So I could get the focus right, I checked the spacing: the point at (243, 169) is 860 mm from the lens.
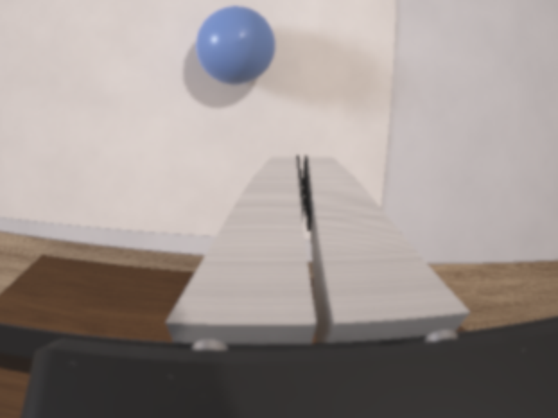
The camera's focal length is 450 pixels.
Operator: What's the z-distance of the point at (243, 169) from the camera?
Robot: 860 mm
